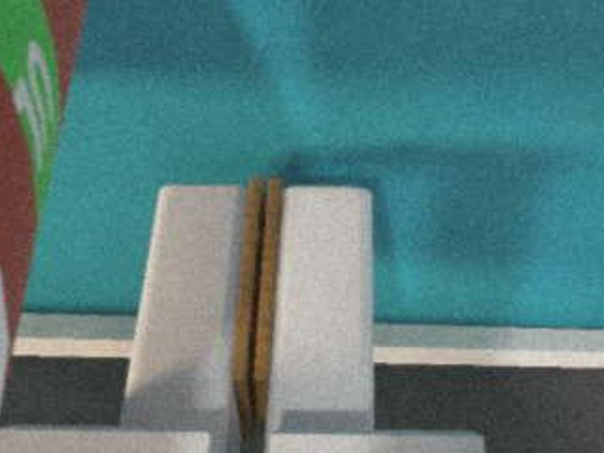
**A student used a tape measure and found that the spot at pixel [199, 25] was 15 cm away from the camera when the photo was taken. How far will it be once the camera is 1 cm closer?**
14 cm

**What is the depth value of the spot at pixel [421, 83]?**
about 16 cm

